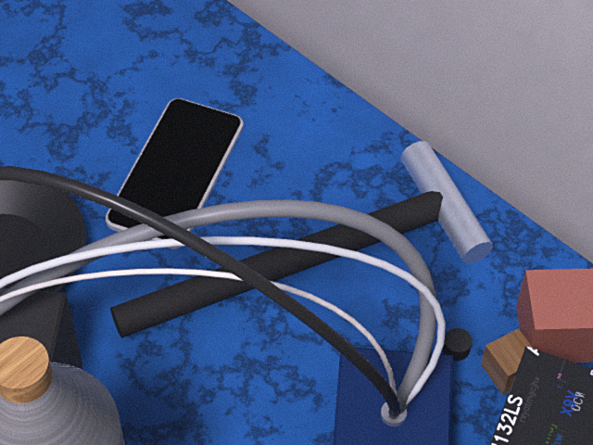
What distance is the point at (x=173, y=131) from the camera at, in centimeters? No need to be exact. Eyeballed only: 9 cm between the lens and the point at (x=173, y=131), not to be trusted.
118 cm

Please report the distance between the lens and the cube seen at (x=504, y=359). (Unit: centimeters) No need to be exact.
103 cm

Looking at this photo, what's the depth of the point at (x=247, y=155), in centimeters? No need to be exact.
117 cm

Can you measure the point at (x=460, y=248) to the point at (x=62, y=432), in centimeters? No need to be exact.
46 cm

